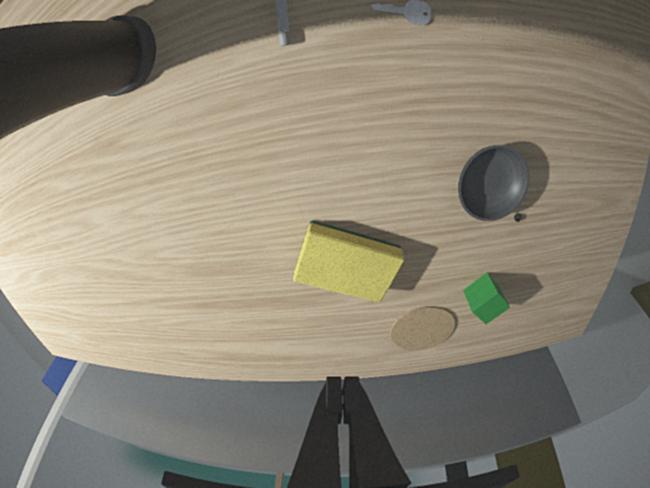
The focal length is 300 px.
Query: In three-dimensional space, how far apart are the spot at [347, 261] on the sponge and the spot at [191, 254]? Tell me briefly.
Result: Straight line: 8.1 inches.
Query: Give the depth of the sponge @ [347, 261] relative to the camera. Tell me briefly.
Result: 13 inches or so.
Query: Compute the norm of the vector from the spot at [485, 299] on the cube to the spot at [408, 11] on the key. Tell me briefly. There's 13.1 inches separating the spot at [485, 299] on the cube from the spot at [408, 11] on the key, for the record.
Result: From what you told me, 13.1 inches.
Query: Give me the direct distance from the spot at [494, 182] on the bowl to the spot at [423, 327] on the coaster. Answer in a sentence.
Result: I get 9.3 inches.
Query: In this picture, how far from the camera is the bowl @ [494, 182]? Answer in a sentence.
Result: The camera is 11.5 inches from the bowl @ [494, 182].
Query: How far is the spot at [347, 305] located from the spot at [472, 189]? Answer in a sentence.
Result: It comes to 8.7 inches.
